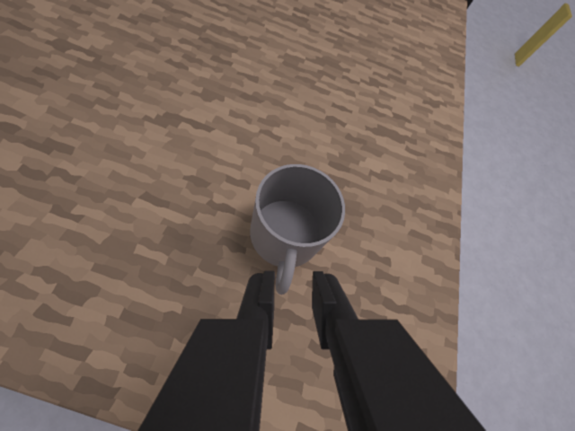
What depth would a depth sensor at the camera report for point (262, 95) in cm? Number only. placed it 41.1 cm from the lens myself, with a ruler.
41.1
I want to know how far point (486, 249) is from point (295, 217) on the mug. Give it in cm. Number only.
151.5
